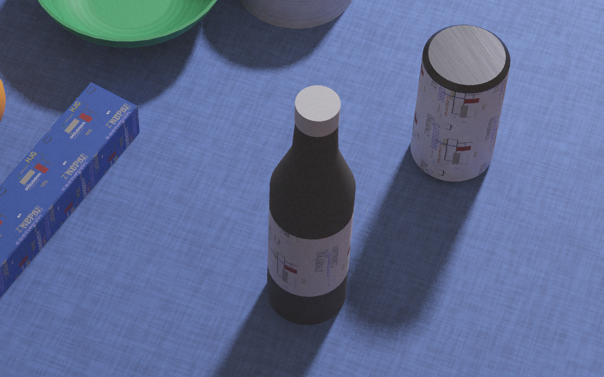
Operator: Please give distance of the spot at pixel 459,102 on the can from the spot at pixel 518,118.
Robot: Approx. 14cm.
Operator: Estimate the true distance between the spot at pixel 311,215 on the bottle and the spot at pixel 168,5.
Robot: Approx. 36cm.
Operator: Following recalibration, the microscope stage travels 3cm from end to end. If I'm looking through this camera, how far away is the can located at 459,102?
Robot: Approx. 138cm.
